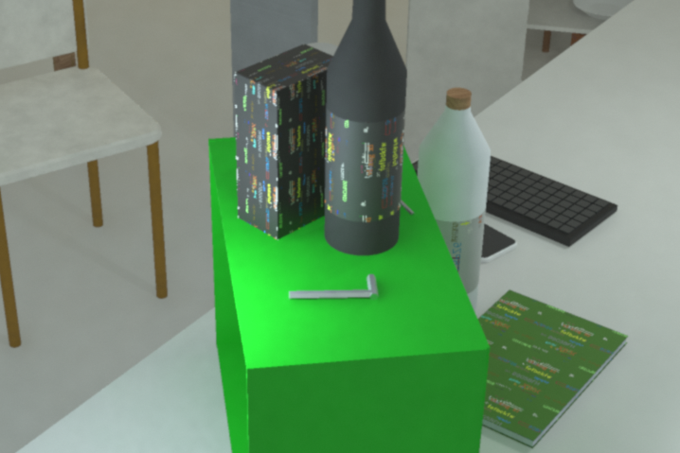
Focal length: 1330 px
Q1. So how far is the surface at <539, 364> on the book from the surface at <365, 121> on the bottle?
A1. 0.53 m.

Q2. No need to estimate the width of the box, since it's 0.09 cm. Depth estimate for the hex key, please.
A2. 1.26 m.

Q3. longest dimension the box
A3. 0.19 m.

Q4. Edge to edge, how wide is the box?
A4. That 0.09 cm doesn't fit this picture. I'd estimate 0.09 m.

